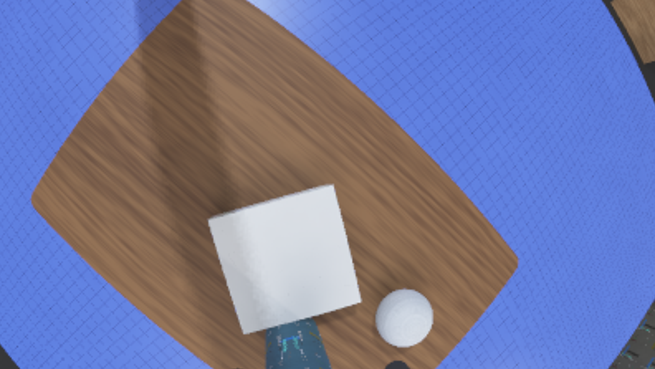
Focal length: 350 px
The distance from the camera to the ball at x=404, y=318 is 295mm.
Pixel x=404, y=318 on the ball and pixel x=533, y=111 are 291mm apart.
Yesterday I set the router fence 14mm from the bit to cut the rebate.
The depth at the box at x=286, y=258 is 293mm.
